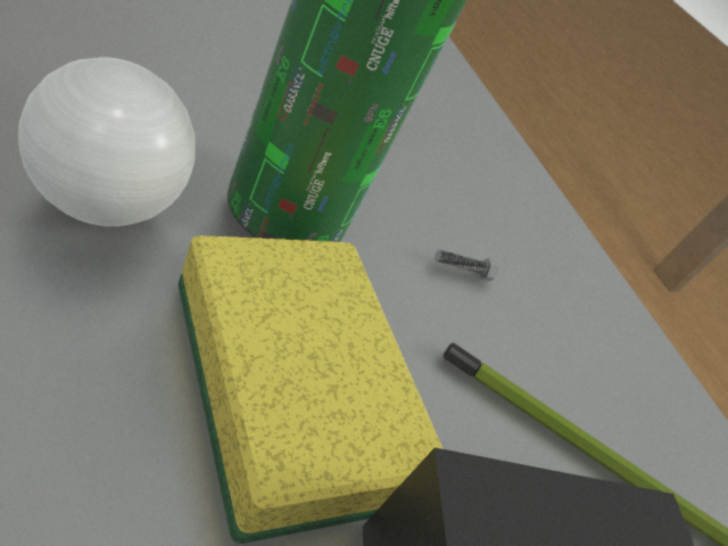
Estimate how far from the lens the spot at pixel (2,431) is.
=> about 175 millimeters
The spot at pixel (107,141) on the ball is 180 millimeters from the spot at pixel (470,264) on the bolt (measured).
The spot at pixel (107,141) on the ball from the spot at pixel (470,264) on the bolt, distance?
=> 180 millimeters
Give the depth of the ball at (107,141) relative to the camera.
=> about 217 millimeters
